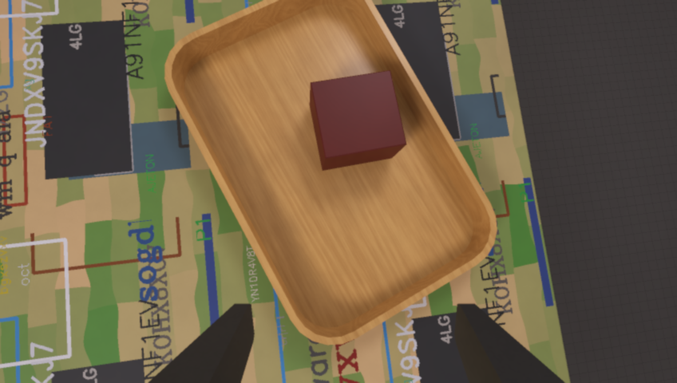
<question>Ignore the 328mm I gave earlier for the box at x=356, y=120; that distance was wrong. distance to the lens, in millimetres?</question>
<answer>Roughly 295mm.</answer>
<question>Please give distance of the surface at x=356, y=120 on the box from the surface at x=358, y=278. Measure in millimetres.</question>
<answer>Roughly 138mm.</answer>
